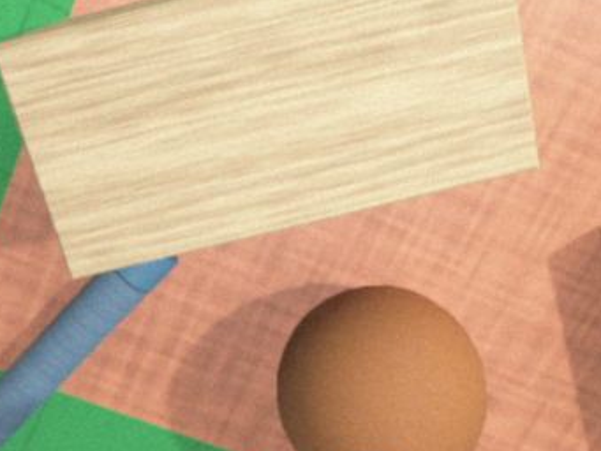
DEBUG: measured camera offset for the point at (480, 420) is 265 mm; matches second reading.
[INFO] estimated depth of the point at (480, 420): 265 mm
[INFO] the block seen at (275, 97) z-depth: 196 mm
